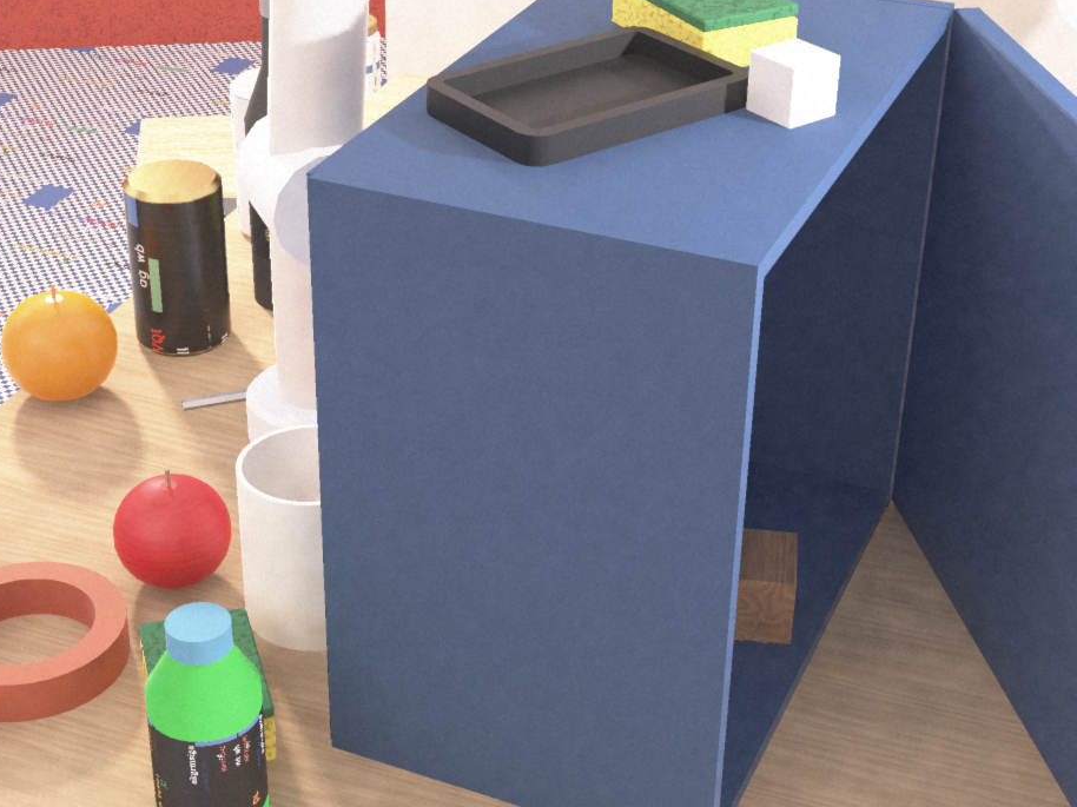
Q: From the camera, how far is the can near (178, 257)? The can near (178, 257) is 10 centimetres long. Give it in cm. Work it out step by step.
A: Physical span ≈ 10.0 cm (as stated)
Opposite edges: (170, 159), (183, 355)
Apparent span = √((183 − 170)² + (355 − 159)²) = 196 px
Focal length ≈ 1950 px
Depth = focal length × physical span ÷ apparent span = 1950 × 10.0 ÷ 196 = 99.5 cm
